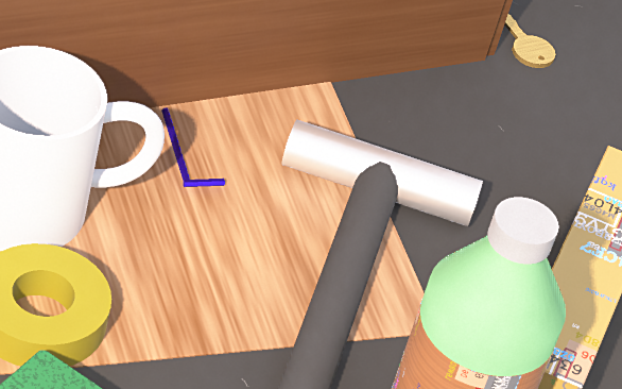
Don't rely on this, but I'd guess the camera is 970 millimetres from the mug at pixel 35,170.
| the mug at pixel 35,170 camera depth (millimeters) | 1159 |
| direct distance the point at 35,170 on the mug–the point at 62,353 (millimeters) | 94 |
